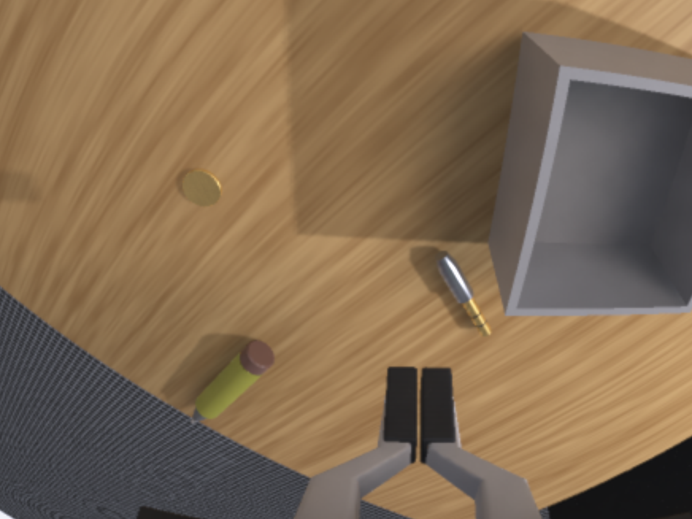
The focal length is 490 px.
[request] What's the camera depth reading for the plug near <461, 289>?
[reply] 22.5 centimetres
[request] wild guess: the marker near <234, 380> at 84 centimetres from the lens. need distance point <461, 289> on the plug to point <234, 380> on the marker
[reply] 13.7 centimetres
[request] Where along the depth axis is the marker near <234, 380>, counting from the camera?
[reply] 27.1 centimetres
